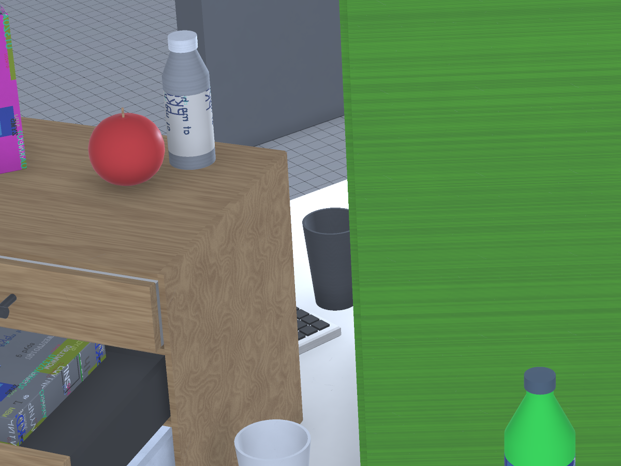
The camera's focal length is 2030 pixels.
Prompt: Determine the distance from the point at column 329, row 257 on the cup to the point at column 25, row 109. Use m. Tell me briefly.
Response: Approximately 2.48 meters.

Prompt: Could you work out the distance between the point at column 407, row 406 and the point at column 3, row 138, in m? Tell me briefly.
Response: About 0.5 meters.

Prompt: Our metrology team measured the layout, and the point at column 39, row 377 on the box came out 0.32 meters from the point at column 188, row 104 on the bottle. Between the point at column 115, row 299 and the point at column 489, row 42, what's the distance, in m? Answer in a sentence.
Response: I get 0.43 meters.

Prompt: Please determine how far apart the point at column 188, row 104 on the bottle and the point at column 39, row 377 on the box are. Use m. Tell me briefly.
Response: Straight line: 0.32 meters.

